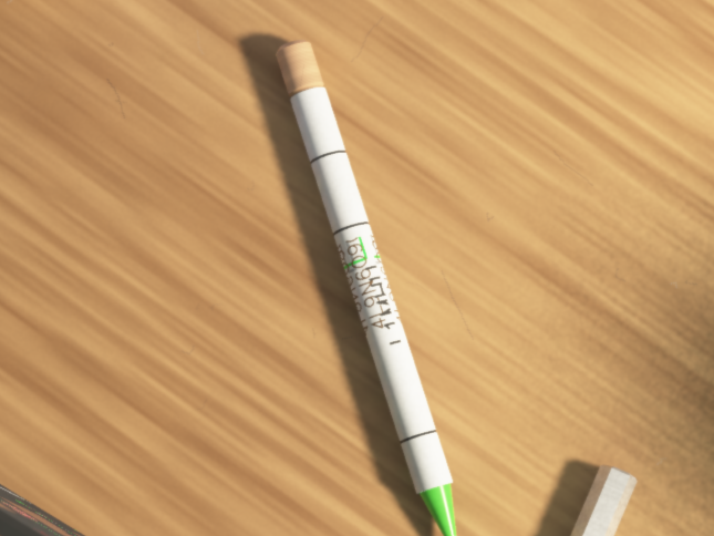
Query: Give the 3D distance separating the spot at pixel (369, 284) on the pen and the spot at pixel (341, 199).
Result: 1.8 cm.
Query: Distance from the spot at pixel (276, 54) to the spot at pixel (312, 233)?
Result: 3.7 cm.
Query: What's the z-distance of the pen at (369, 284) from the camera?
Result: 46.6 cm.
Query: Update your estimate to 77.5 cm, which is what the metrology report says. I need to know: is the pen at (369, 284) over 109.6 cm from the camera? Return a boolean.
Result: False
